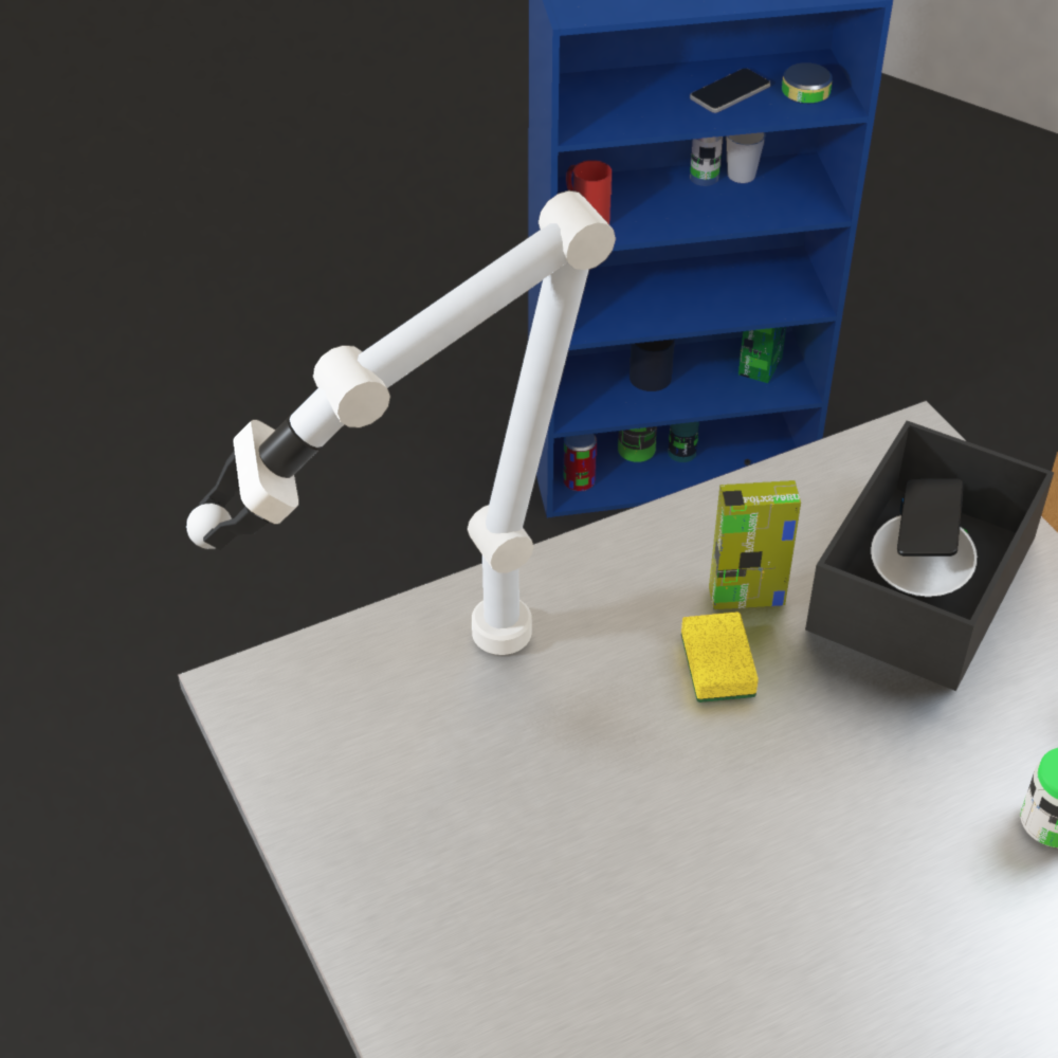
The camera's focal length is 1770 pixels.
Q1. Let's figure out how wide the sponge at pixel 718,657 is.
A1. I'd put it at 0.08 meters.

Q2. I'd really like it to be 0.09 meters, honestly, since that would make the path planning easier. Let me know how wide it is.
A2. I'd say 0.08 meters.

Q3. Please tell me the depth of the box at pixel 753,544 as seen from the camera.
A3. About 2.18 meters from the camera.

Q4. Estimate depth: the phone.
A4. It's 2.24 meters away.

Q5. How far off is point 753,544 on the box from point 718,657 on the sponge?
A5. I get 0.15 meters.

